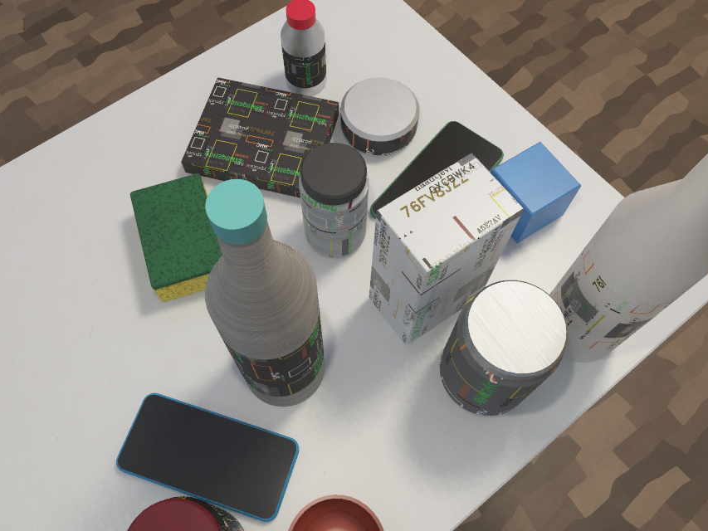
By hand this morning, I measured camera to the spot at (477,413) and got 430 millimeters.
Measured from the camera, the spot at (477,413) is 430 millimeters away.
